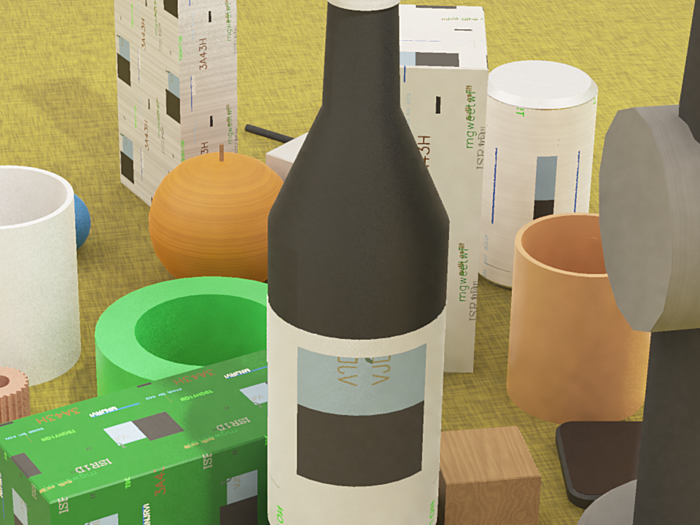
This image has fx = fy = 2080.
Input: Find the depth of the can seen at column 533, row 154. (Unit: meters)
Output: 1.165
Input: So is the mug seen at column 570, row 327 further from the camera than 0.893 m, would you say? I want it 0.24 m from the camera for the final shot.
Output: yes
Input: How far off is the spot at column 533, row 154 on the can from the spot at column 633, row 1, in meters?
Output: 0.522
